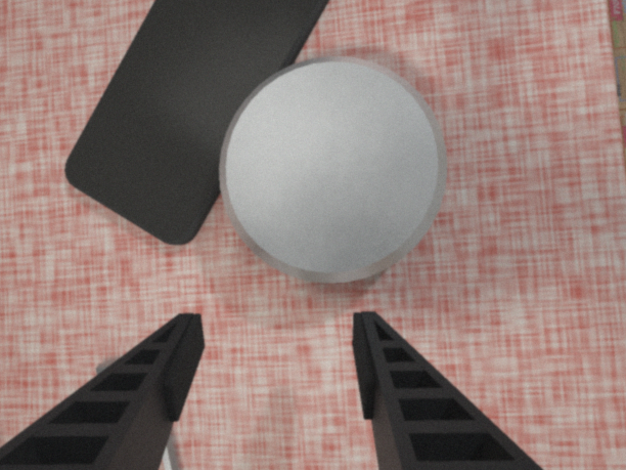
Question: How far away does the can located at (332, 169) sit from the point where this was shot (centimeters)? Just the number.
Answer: 15

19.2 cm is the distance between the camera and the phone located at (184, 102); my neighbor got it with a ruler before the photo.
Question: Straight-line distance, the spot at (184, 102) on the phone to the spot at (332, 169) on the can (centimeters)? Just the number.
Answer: 8.5

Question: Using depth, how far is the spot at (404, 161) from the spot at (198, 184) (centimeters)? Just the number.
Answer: 9.4

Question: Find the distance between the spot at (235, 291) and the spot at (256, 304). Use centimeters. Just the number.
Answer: 1.2

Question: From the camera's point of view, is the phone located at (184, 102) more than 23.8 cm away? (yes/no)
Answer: No

